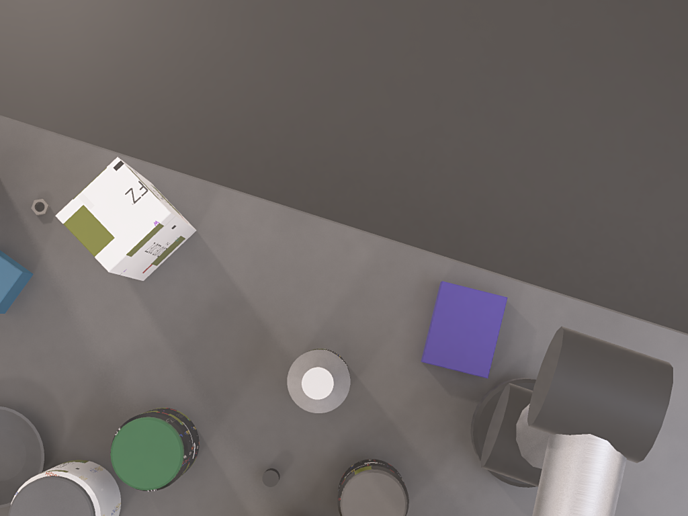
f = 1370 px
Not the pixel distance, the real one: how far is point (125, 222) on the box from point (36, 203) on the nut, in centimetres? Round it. 25 cm.
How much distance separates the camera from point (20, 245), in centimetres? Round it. 148 cm.
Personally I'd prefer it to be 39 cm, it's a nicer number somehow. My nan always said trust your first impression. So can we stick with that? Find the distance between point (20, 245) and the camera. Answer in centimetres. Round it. 148 cm.
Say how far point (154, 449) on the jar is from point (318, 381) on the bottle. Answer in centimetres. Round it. 18 cm.
